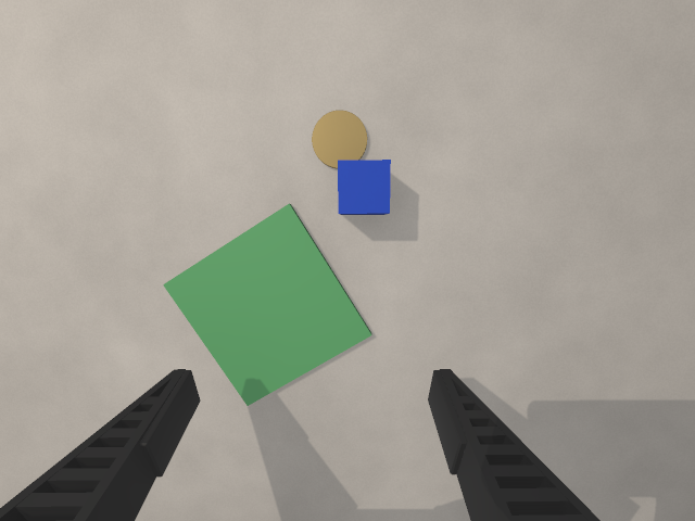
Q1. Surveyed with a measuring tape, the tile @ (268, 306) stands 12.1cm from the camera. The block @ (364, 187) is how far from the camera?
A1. 9.9cm.

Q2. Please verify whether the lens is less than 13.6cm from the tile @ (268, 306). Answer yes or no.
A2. Yes.

